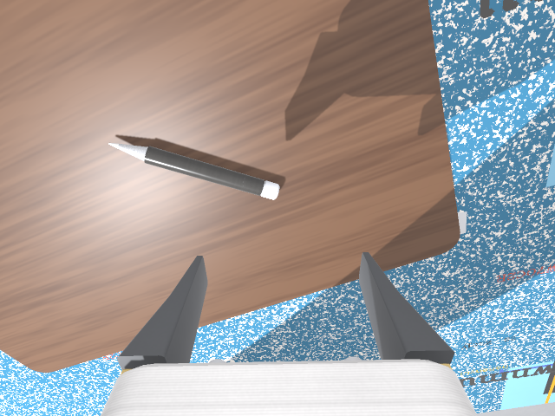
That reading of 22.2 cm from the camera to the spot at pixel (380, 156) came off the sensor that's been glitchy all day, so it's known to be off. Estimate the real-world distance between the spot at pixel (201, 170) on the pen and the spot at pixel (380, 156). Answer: 10.3 cm
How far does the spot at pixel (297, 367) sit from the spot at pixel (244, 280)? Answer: 16.7 cm
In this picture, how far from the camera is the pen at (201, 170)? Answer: 17.7 cm
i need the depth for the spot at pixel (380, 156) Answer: 18.5 cm
